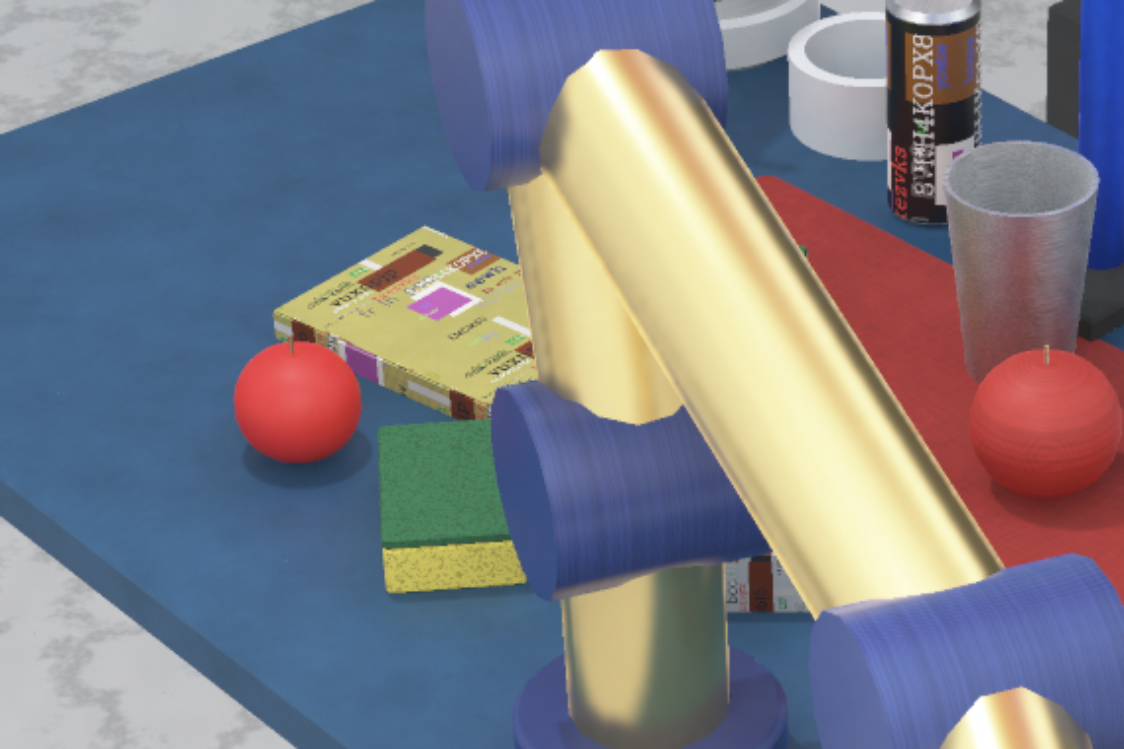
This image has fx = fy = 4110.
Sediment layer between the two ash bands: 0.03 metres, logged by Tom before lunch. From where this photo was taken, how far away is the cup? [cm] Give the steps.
True size ~ 6.9 cm
Edge pixels: (955, 267), (1087, 250)
Apparent size = sqrt((1087 - 955)**2 + (267 - 250)**2) = 133 px
Distance = focal length * true size / apparent size = 4110 * 6.9 / 133 = 213.2 cm
